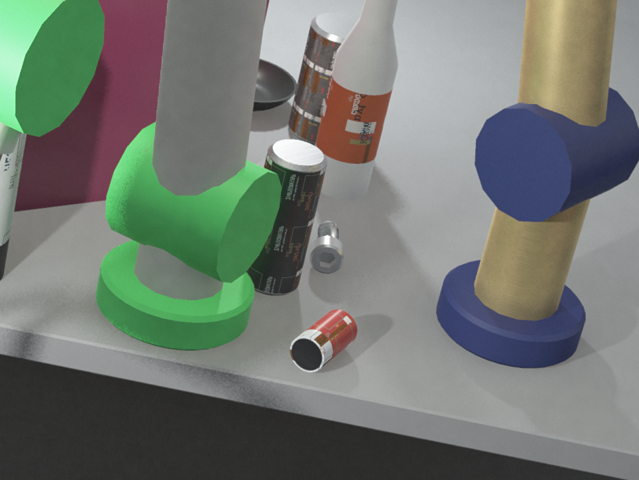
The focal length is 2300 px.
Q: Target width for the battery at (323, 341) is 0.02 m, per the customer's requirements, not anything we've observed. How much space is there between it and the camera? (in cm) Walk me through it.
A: Real size ≈ 3.3 cm
Edges: (311, 325), (335, 355)
Size in the image = √((335 - 311)² + (355 - 325)²) = 38 px
Depth = focal length × real size / size in the image = 2300 × 3.3 / 38 = 199.7 cm
